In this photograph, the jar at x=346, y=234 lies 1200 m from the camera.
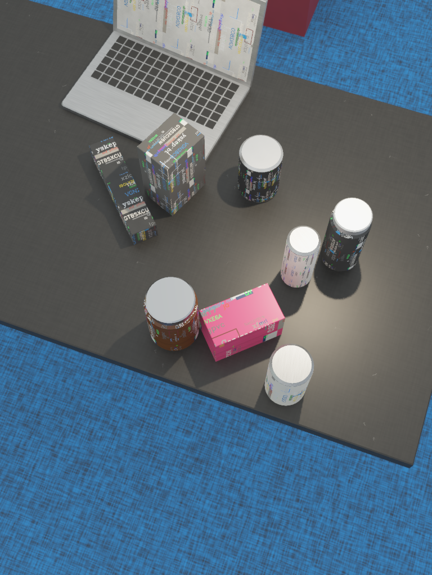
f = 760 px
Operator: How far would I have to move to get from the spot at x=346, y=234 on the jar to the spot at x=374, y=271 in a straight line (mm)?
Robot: Roughly 151 mm
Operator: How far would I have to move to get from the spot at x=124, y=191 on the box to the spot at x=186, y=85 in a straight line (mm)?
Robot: Roughly 270 mm
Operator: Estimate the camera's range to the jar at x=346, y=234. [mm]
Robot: 1200 m can't be right. It looks like about 1179 mm.
